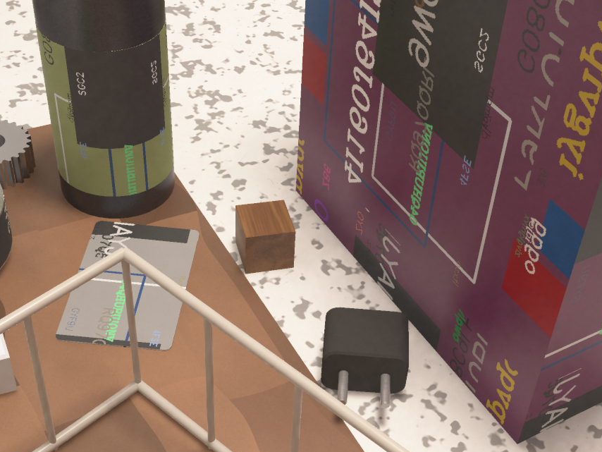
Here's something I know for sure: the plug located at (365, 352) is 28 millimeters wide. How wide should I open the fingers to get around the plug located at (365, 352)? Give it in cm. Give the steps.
Actual size = 2.8 cm (given)
There's nothing to calculate: the width is 2.8 cm.
